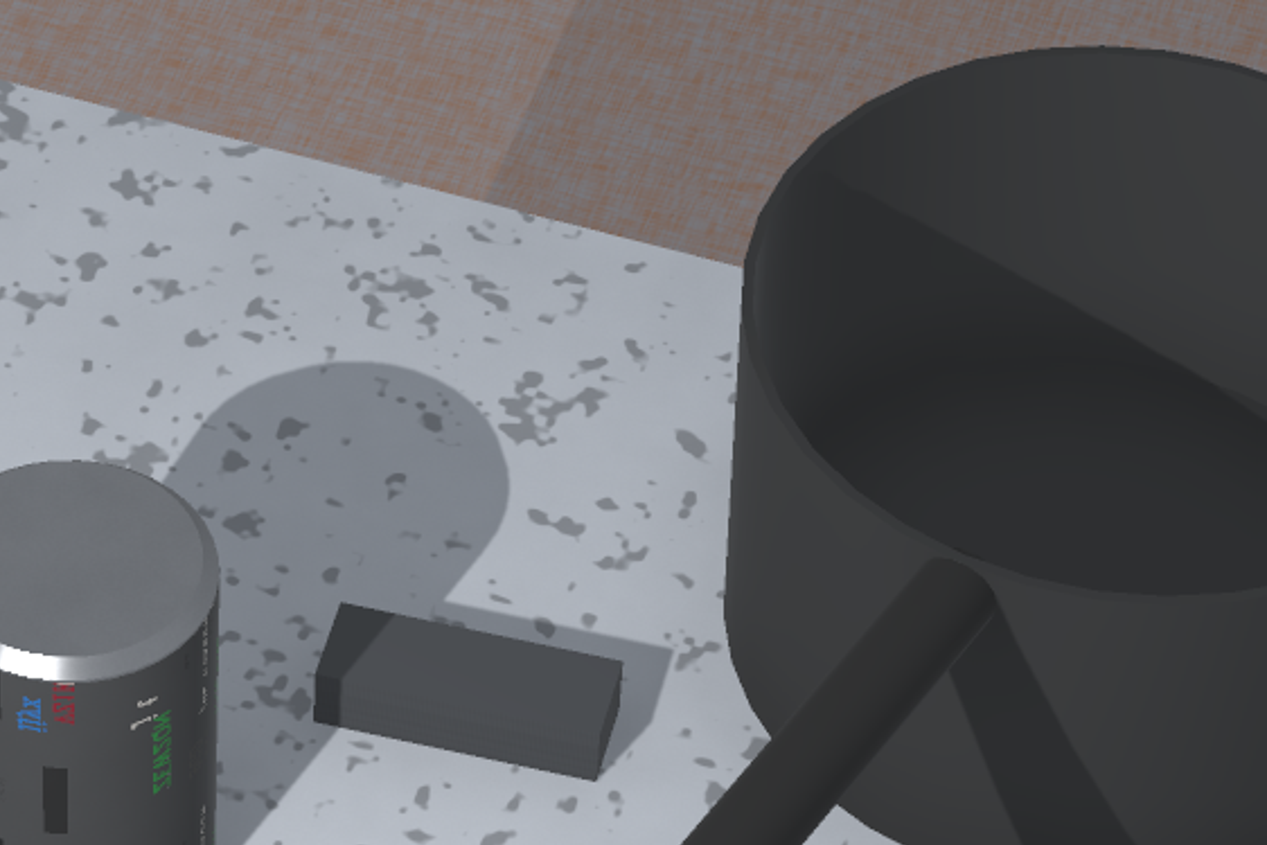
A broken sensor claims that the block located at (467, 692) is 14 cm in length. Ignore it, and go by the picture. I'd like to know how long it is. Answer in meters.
Approx. 0.08m.

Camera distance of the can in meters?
Approx. 1.7m.

